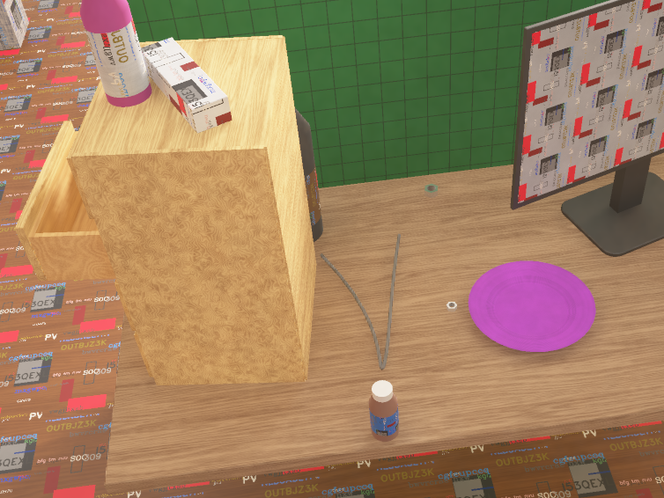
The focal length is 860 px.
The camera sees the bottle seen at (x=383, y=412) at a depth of 123 centimetres.
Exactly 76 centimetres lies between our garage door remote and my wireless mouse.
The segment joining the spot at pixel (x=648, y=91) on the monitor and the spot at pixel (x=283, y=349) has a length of 73 centimetres.
